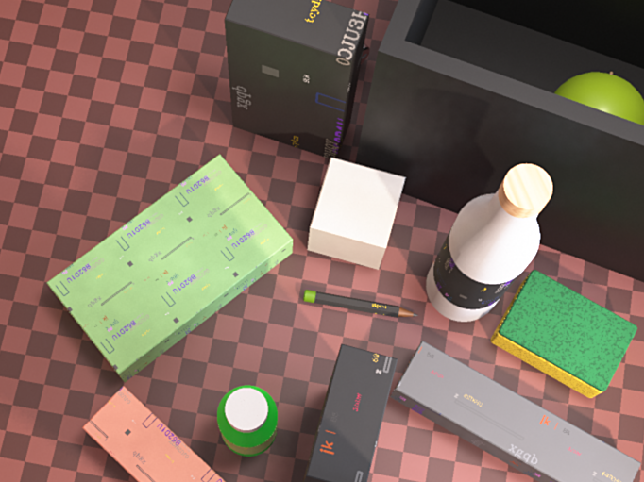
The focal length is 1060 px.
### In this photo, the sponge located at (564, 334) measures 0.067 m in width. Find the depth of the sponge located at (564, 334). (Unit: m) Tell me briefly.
0.825 m.

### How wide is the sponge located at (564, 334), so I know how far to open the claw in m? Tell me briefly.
0.067 m

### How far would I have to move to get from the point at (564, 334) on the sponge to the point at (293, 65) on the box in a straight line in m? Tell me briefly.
Straight line: 0.296 m.

